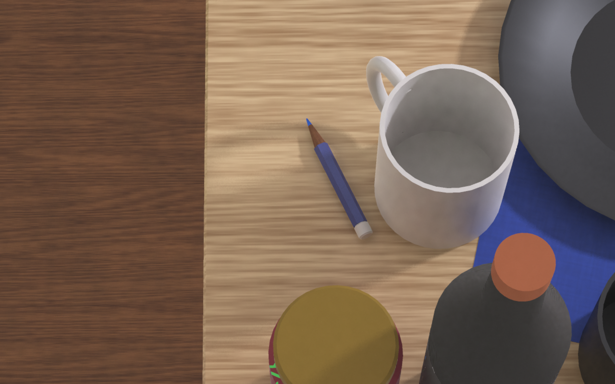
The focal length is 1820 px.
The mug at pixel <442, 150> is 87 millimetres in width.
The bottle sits 931 millimetres from the camera.
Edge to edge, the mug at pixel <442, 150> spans 87 millimetres.
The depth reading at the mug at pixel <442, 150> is 1224 millimetres.
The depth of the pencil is 1210 millimetres.
